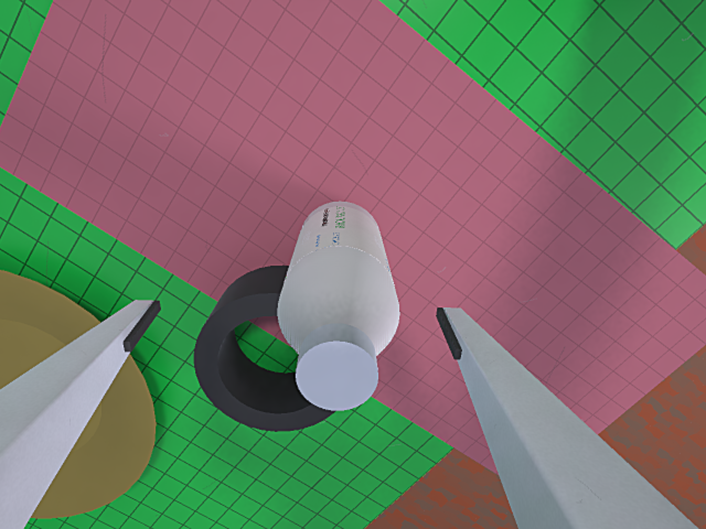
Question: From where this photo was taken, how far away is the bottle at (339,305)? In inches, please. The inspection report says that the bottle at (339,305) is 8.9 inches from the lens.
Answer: 8.9 inches from the camera.

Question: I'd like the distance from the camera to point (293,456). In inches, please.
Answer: 19.1 inches.

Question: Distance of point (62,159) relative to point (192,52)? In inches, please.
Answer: It comes to 5.8 inches.

